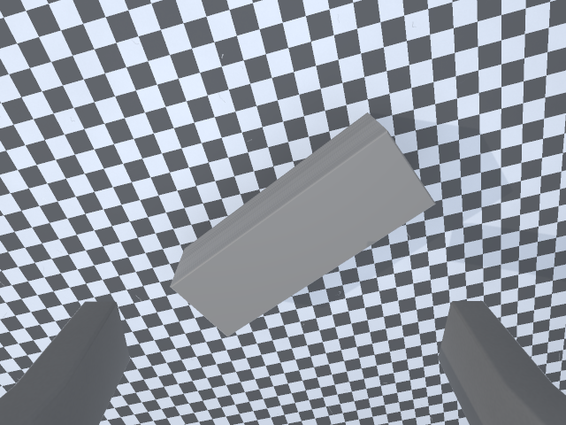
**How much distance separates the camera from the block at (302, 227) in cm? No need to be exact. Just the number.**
18

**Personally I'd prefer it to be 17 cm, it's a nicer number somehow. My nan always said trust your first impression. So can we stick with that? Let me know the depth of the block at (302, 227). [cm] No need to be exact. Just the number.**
18

